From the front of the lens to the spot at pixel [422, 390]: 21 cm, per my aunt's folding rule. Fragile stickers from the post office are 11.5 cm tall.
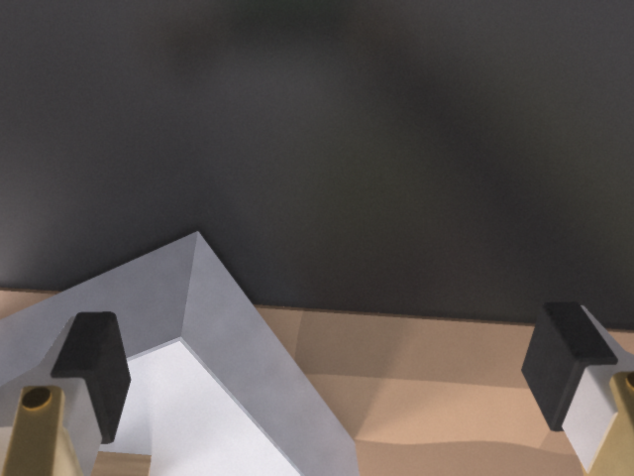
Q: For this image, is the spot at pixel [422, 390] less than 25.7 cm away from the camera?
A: yes
